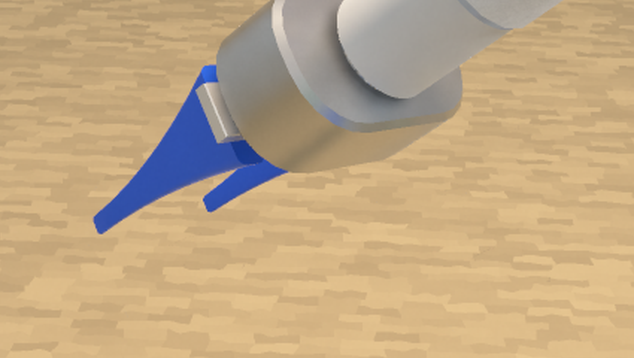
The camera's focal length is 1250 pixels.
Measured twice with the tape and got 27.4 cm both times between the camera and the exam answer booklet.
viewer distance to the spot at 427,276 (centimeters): 84.2
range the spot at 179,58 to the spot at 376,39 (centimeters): 71
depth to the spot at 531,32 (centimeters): 117.7
